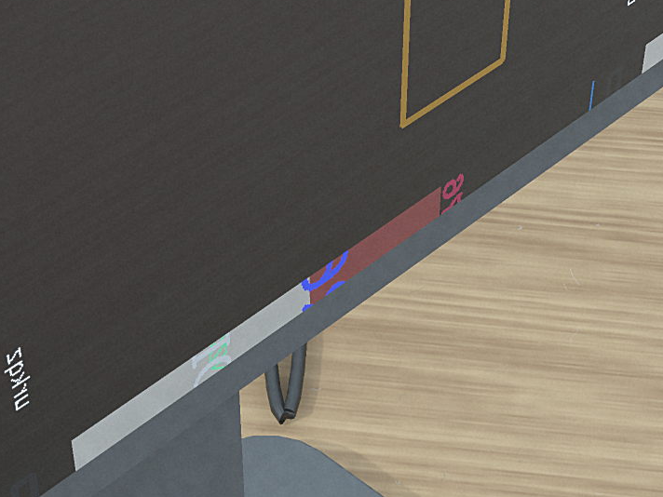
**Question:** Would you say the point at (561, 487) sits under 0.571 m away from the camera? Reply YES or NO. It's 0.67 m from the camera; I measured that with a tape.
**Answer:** NO

